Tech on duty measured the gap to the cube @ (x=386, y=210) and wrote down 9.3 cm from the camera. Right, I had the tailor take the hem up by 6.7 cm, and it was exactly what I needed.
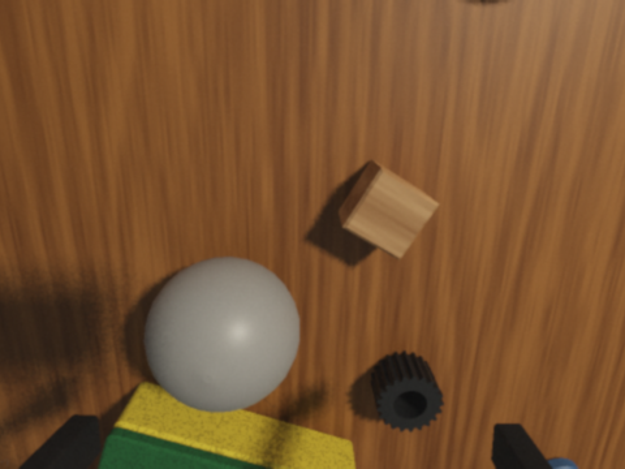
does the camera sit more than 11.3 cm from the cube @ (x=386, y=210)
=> Nope.
